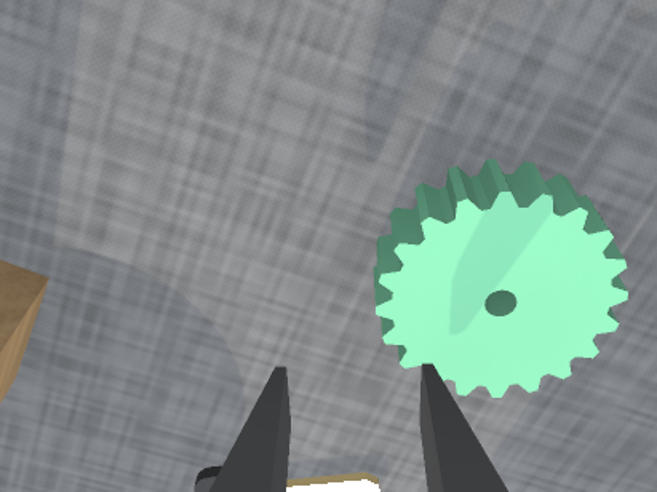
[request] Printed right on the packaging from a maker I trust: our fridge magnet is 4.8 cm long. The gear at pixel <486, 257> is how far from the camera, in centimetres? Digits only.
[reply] 14
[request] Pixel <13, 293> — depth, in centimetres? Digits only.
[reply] 15.4
